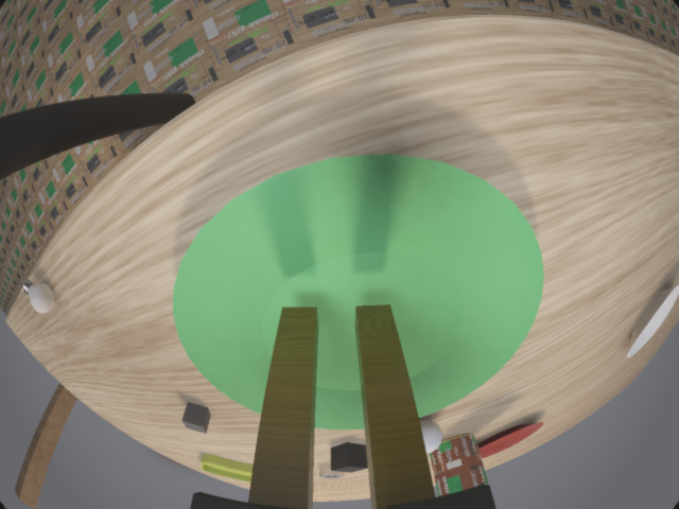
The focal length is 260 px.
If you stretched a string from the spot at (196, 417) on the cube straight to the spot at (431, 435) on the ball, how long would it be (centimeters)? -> 20.7 centimetres
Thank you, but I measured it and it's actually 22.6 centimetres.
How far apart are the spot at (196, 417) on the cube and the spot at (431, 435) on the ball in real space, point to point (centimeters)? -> 22.6 centimetres
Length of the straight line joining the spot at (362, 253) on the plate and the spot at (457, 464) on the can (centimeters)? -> 33.5 centimetres
